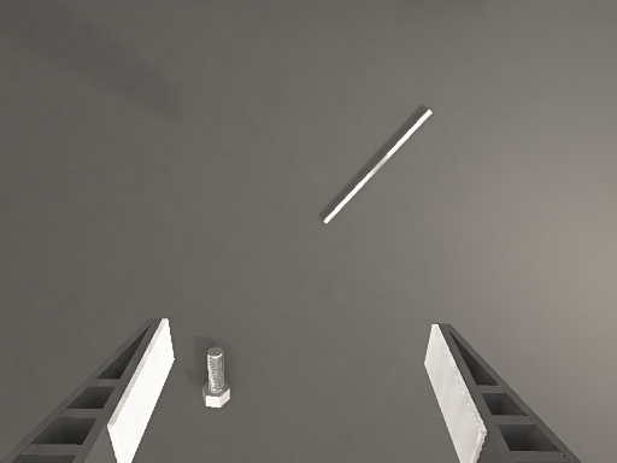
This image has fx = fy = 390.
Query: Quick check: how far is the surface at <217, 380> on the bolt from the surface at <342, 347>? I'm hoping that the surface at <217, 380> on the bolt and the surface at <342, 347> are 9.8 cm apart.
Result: 8.2 cm
